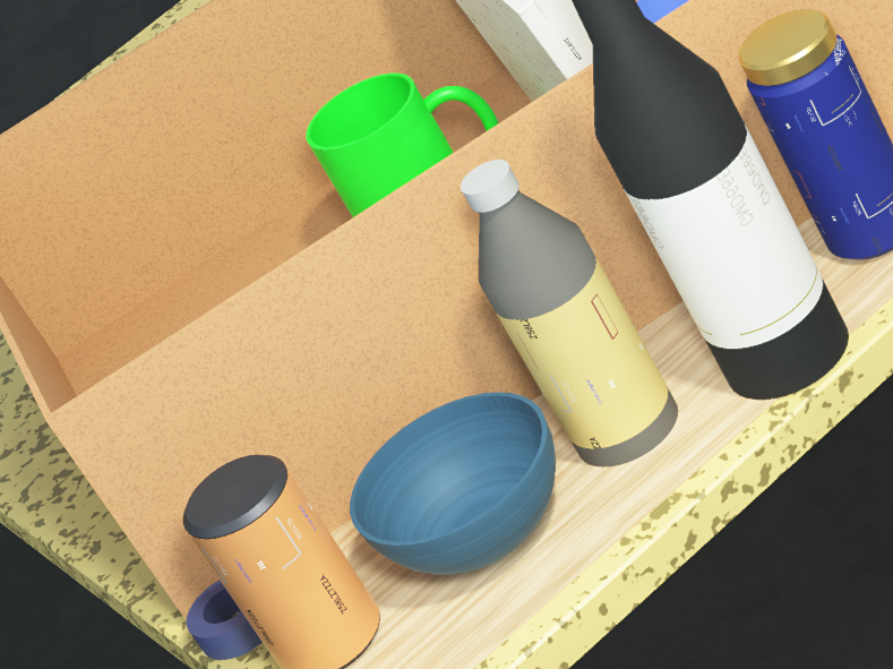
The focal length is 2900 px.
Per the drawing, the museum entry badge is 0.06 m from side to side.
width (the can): 0.06 m
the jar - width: 0.06 m
